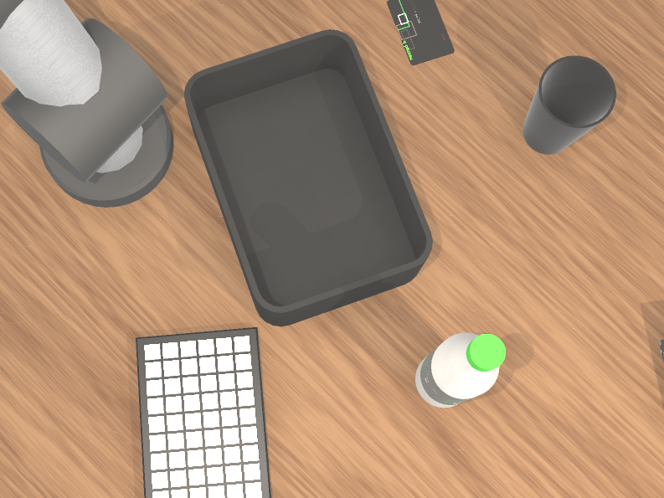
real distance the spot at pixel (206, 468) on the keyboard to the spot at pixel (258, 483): 56 mm
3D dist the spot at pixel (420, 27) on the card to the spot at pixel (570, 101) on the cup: 193 mm
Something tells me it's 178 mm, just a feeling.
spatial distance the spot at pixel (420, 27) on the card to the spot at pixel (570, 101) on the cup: 193 mm
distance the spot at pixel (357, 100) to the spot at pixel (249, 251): 208 mm
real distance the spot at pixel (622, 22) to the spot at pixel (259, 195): 471 mm
